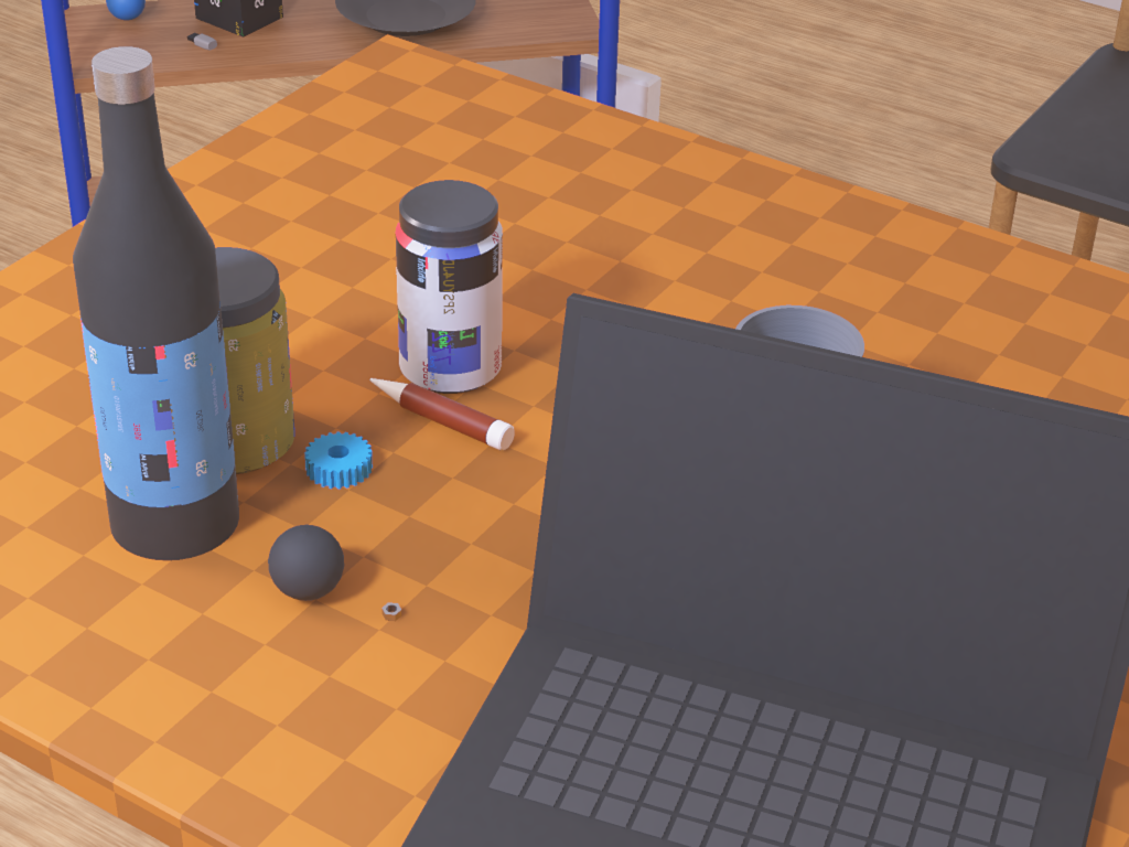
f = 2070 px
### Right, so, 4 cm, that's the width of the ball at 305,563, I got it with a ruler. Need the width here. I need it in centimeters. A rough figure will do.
4 cm.

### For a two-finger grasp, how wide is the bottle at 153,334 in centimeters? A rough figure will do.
Around 7 cm.

